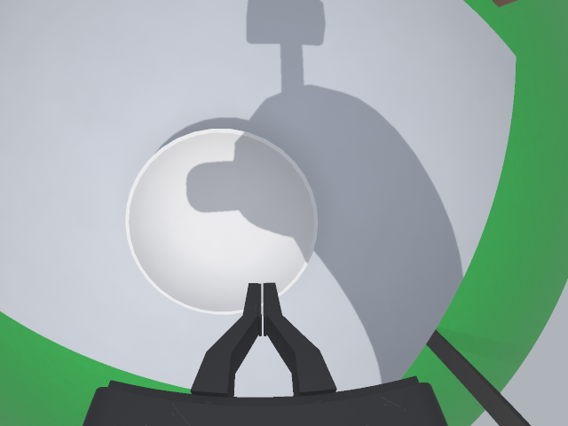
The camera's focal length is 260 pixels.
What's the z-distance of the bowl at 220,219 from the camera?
21 centimeters

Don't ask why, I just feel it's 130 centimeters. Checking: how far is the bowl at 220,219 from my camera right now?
21 centimeters

